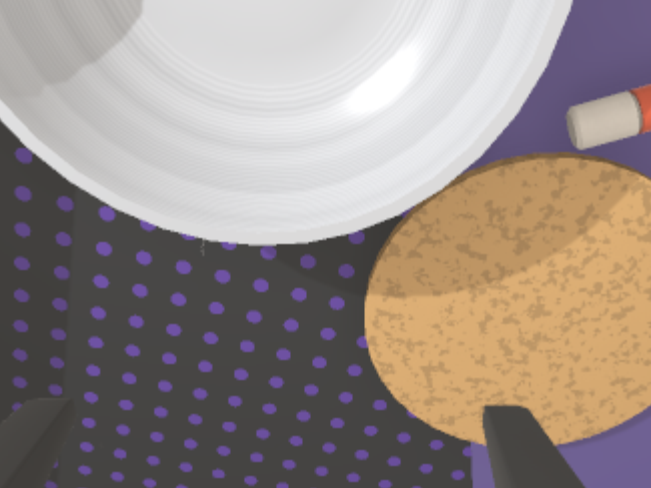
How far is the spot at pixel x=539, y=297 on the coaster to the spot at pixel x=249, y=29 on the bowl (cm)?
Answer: Straight line: 9.7 centimetres.
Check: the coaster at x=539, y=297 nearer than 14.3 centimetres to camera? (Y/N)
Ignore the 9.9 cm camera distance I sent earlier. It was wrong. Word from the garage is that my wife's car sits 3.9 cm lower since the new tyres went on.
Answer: N
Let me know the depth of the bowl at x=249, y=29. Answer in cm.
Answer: About 14.3 centimetres from the camera.
